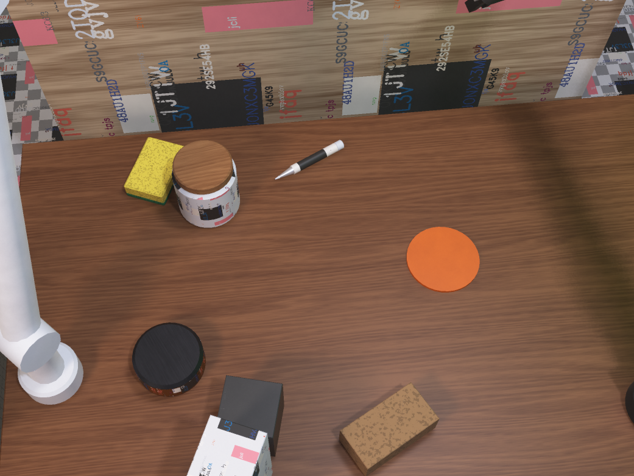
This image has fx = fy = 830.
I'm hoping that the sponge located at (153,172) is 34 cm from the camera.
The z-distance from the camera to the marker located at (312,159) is 115.2 cm.
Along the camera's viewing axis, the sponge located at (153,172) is 112.3 cm out.
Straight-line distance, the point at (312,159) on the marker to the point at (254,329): 26 cm.
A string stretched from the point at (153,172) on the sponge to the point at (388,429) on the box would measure 46.8 cm.
